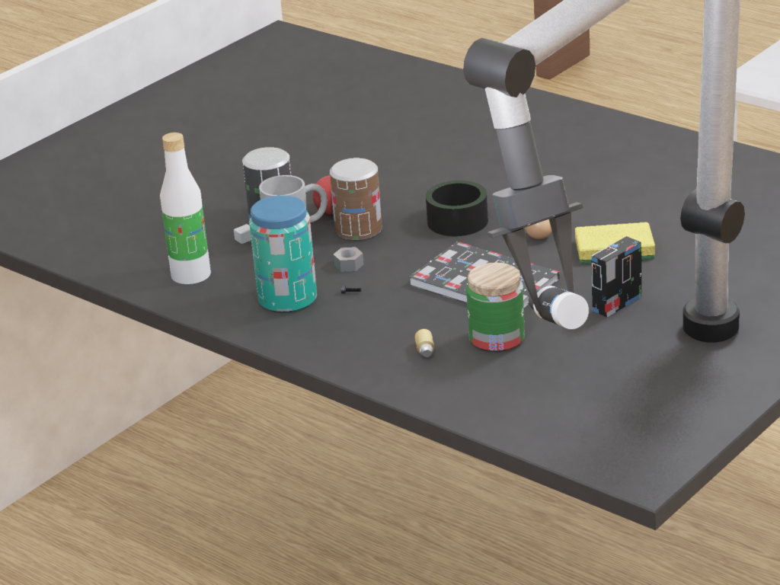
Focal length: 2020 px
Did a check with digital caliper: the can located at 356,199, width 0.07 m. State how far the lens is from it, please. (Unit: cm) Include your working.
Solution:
True size: about 7.0 cm (given)
Edges: (332, 201), (380, 197)
Size in pixels = sqrt((380 - 332)^2 + (201 - 197)^2) = 48 px
Depth = focal length * true size / size in pixels = 2020 * 7.0 / 48 = 294.6 cm
